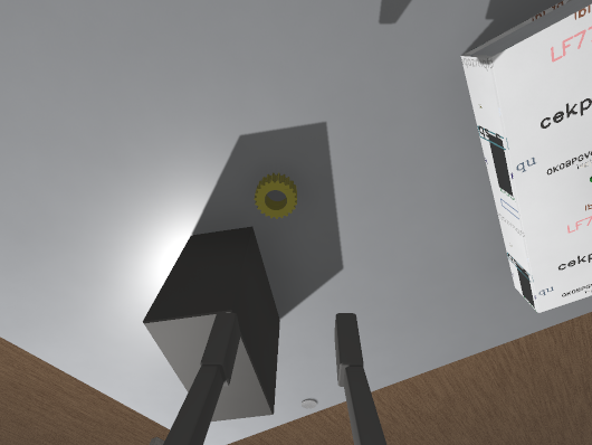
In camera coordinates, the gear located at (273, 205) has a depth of 0.216 m.
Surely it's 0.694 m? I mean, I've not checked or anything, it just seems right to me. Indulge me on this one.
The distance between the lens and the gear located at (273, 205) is 0.216 m.
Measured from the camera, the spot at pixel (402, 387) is 1.861 m away.
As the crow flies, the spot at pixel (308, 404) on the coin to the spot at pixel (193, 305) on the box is 0.27 m.
